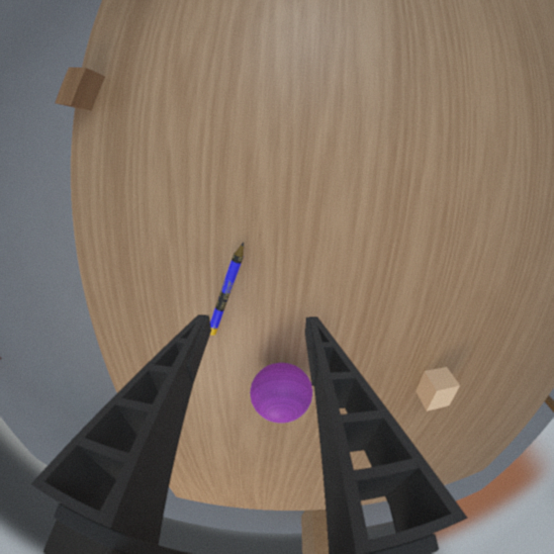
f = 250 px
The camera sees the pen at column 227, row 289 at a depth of 0.233 metres.
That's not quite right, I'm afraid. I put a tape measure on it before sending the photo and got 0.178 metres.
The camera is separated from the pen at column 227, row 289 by 0.178 metres.
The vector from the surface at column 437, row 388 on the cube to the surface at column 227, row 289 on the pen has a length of 0.214 metres.
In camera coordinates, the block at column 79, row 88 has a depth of 0.106 metres.
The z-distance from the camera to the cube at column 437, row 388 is 0.192 metres.
